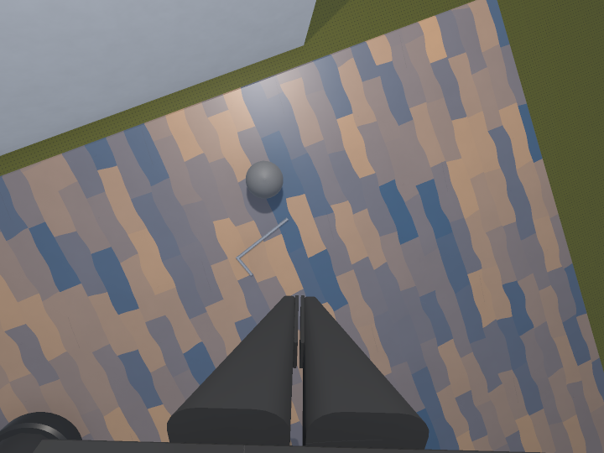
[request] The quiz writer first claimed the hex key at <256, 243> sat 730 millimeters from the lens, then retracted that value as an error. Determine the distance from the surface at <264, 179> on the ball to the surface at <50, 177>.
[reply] It's about 224 millimeters.
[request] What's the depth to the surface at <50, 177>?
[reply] Estimated at 325 millimeters.
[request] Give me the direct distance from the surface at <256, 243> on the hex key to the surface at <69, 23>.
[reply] Straight line: 637 millimeters.
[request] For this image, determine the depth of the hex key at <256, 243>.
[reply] It's 355 millimeters away.
